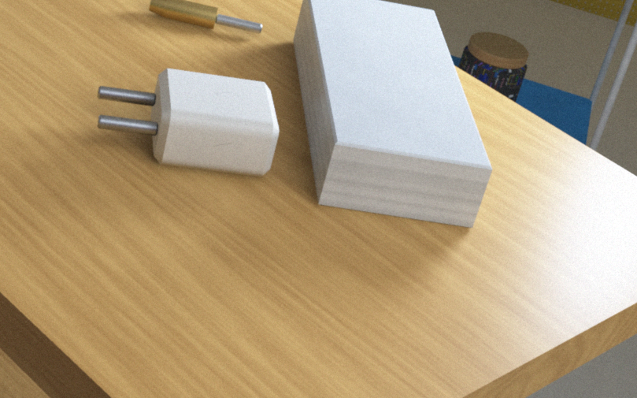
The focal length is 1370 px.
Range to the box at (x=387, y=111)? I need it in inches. Estimated at 18 in.
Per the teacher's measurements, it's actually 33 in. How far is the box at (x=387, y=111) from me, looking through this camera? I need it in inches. You said it's 33 in.
